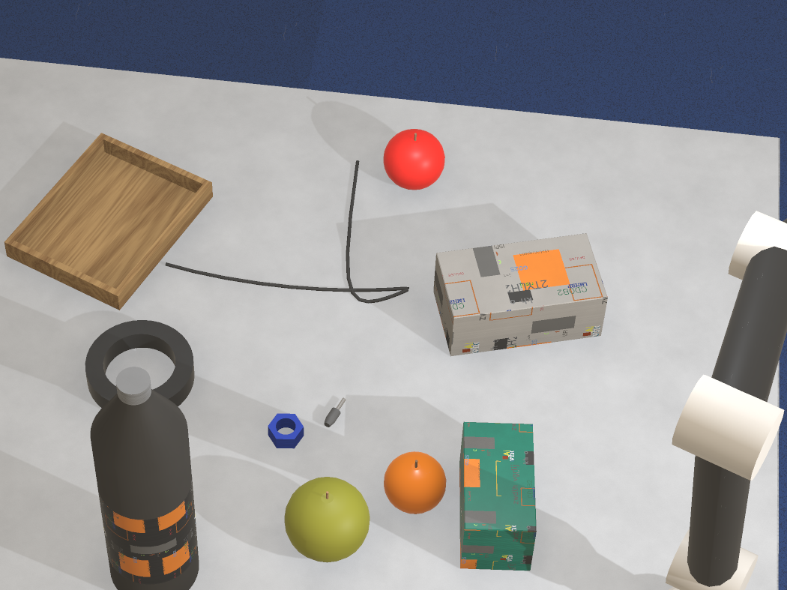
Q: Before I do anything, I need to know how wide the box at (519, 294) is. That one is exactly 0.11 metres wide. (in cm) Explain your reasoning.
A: Real size ≈ 11.0 cm (your figure)
So the width is 11.0 cm.
